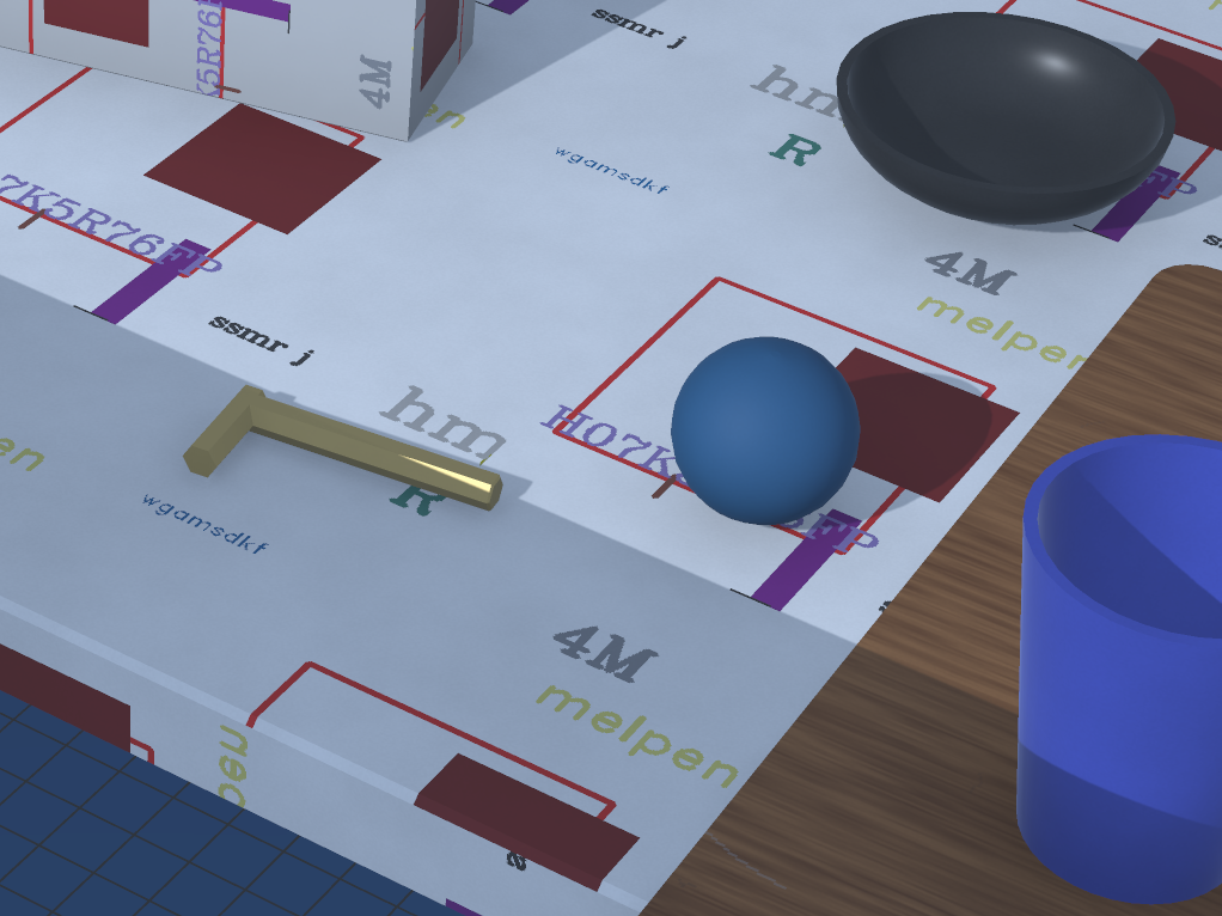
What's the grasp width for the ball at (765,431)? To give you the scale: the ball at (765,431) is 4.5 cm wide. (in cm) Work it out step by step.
True size = 4.5 cm (your figure)
There's nothing to calculate: the width is 4.5 cm.
